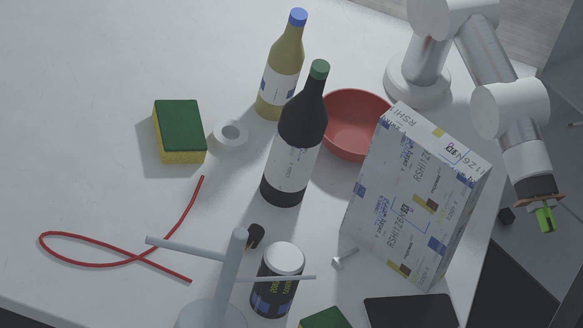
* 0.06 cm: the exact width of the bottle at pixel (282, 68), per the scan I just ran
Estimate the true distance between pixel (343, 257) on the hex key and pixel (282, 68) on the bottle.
Around 0.34 m.

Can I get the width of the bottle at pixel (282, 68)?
It looks closer to 0.06 m, so I'd double-check that 0.06 cm.

